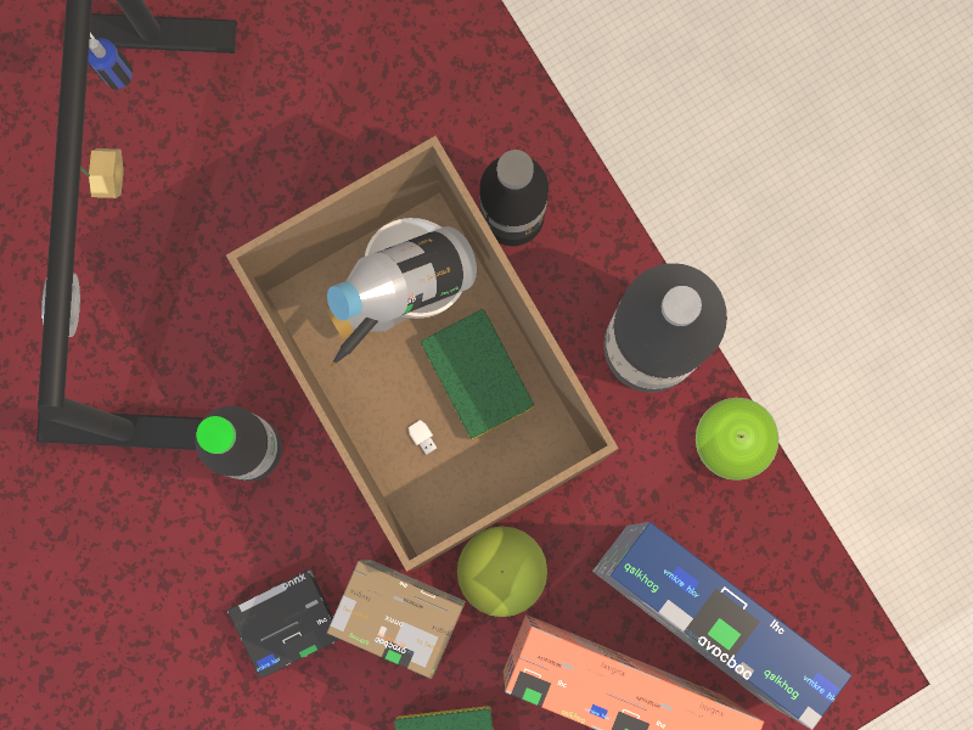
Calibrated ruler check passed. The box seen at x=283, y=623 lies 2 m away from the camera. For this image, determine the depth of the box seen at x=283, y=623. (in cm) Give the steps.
Distance from the camera ≈ 200.0 cm (from the question)
So the depth is 200.0 cm.
